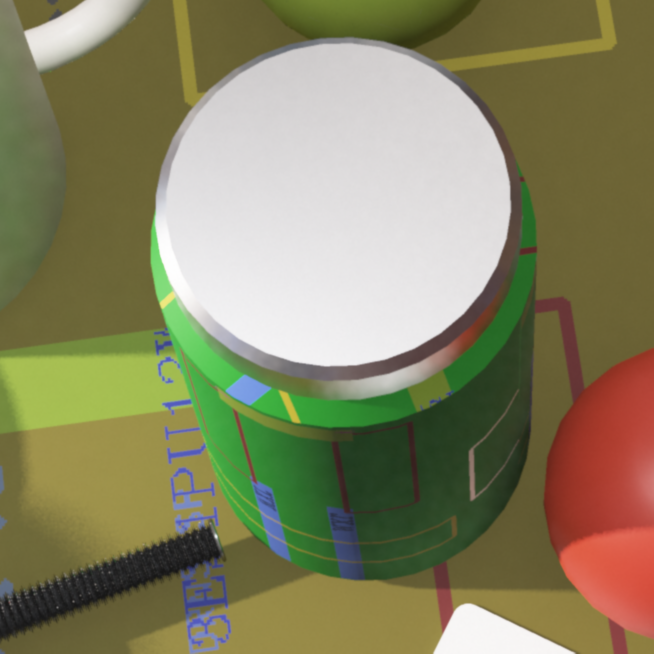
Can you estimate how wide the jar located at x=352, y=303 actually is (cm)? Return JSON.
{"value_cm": 6.5}
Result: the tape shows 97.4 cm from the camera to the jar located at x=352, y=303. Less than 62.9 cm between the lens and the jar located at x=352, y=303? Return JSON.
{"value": false}
